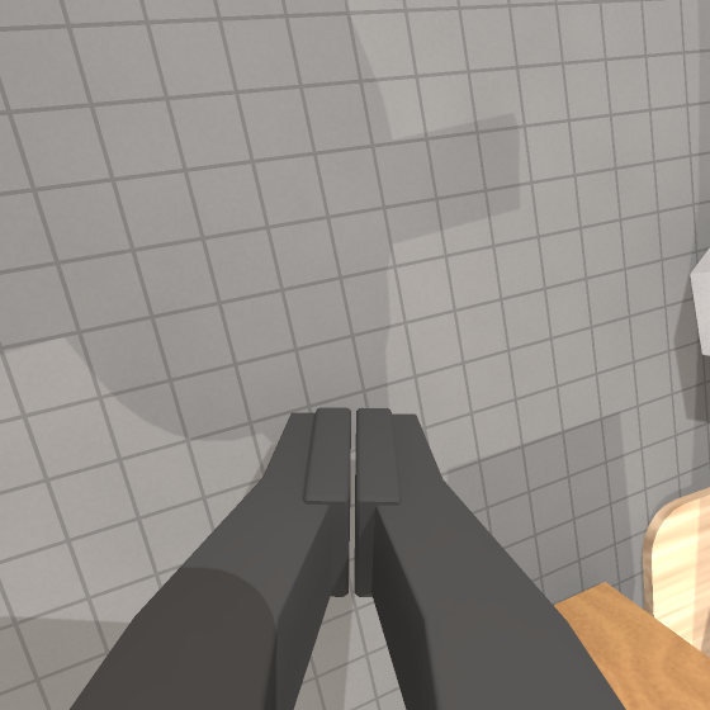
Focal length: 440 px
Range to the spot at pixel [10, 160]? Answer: about 7 cm
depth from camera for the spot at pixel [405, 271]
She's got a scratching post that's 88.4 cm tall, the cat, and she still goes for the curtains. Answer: about 9.1 cm
